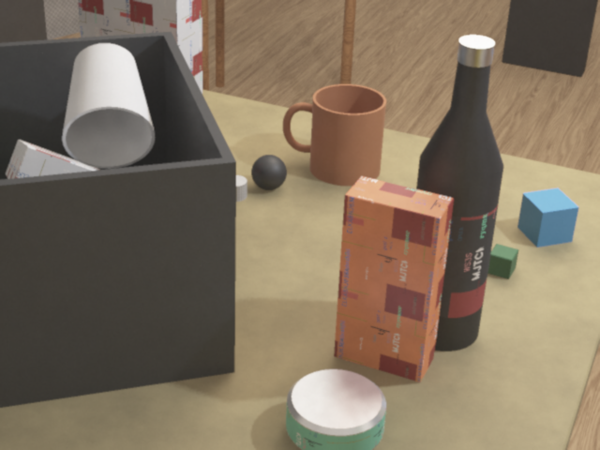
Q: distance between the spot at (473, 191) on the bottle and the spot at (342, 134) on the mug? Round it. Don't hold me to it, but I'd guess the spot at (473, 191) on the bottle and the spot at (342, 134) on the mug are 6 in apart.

14 in

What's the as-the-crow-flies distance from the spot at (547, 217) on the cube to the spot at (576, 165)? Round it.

72 in

